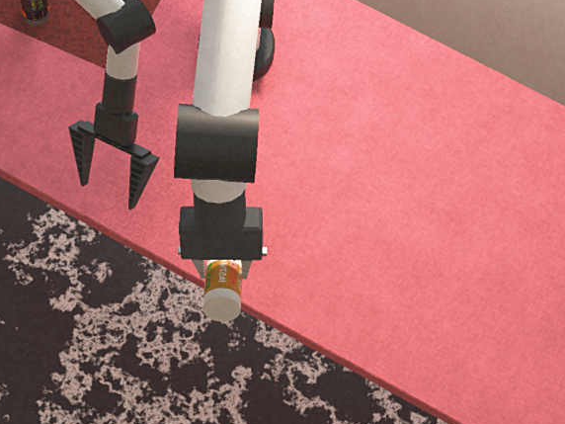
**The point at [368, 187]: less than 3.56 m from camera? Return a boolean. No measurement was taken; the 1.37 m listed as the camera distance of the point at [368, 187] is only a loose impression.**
true

